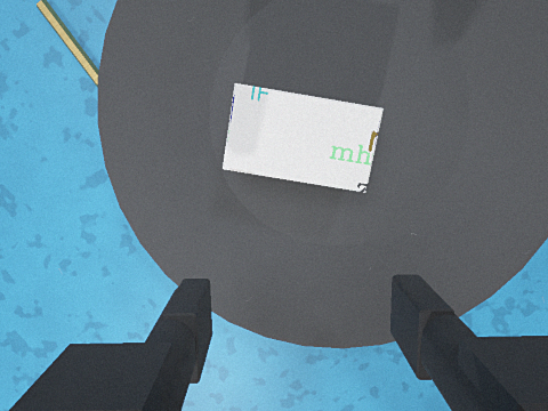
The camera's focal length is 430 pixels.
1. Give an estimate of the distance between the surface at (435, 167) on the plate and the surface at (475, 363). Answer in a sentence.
It's about 15.3 centimeters.
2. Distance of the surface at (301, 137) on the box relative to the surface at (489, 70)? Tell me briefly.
10.7 centimeters
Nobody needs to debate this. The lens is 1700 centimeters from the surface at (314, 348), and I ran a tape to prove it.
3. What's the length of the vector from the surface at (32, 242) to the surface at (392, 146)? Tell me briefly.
Around 19.9 centimeters.
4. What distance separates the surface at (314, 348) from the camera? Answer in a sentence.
It looks closer to 24.4 centimeters, so I'd double-check that 1700 centimeters.
